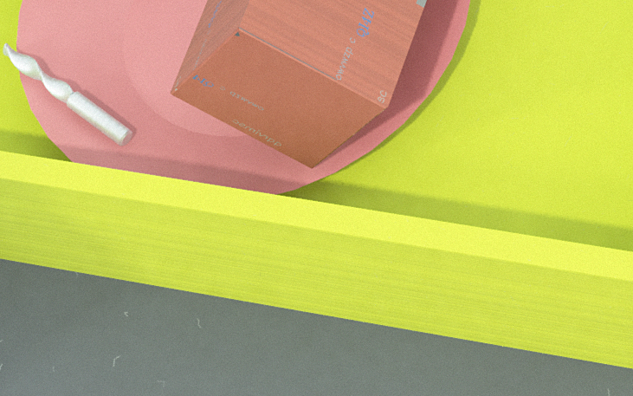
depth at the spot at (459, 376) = 1225 mm.
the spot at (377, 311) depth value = 1236 mm.
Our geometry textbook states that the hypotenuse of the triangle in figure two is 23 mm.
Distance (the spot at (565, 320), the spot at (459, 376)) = 58 mm.
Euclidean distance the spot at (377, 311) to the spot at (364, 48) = 110 mm.
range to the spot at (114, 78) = 1331 mm.
